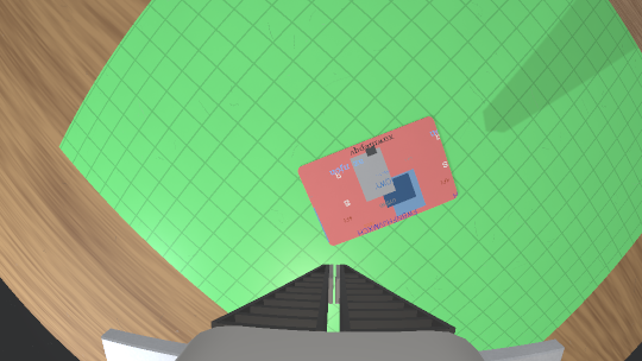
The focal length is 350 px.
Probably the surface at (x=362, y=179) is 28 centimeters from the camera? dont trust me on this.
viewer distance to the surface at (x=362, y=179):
20.7 centimeters.
